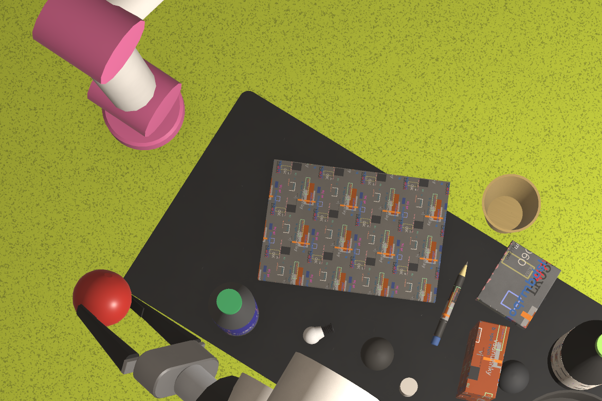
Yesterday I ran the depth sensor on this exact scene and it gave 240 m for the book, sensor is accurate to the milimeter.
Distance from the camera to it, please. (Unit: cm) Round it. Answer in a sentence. I think there's been a mix-up: it looks like 244cm, not 240 m.
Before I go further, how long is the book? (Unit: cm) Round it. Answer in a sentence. My estimate is 23cm.
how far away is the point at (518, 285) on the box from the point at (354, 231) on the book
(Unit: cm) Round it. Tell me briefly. ~22cm
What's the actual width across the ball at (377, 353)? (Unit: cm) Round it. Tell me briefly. Probably around 4cm.
